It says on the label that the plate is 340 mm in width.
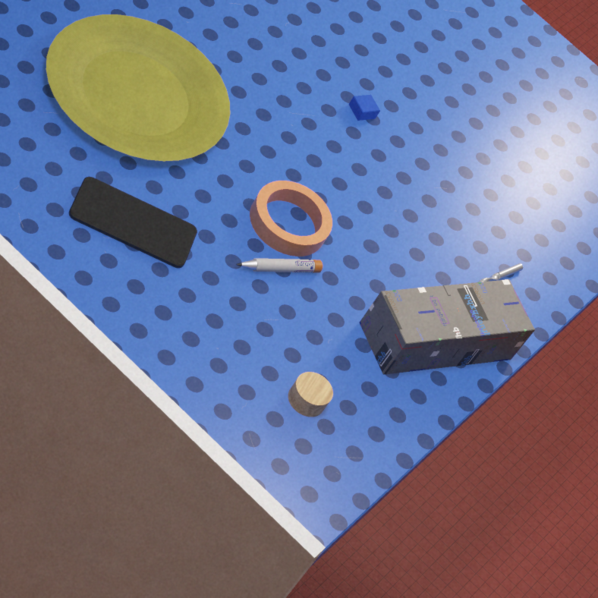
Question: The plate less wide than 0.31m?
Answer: no

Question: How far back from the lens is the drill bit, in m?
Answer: about 3.54m

